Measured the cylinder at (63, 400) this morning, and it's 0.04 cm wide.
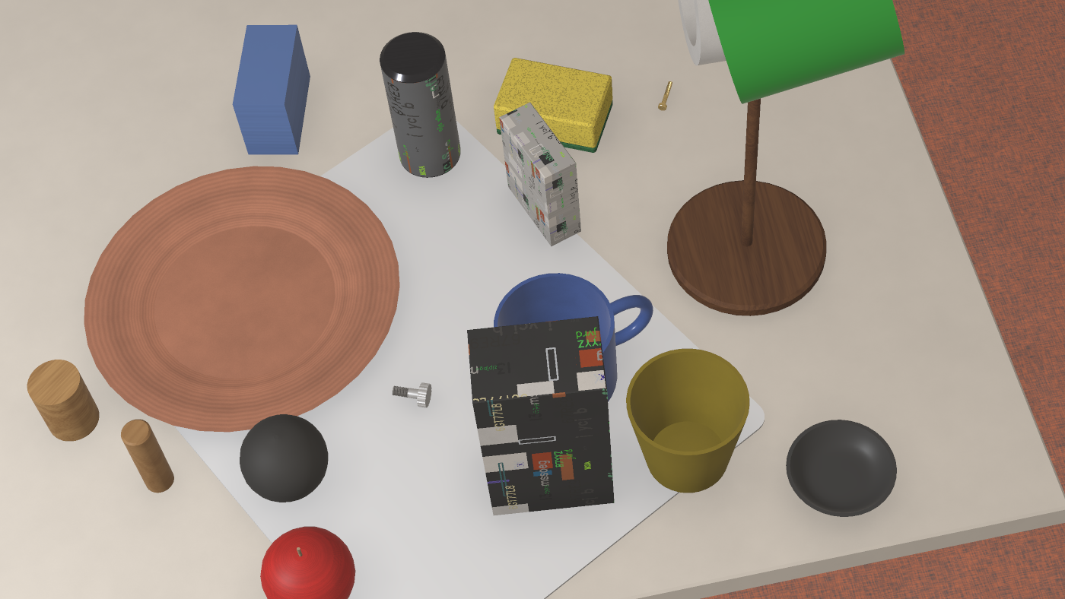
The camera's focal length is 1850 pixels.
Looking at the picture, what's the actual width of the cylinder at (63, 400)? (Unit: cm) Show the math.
0.04 cm can't be right, so I'll go by the picture.
Distance ≈ 142.8 cm
Edges: (40, 413), (86, 387)
Span in pixels = √((86 − 40)² + (413 − 387)²) = 53 px
Actual span = distance × span in pixels ÷ focal length = 142.8 × 53 ÷ 1850 = 4.1 cm
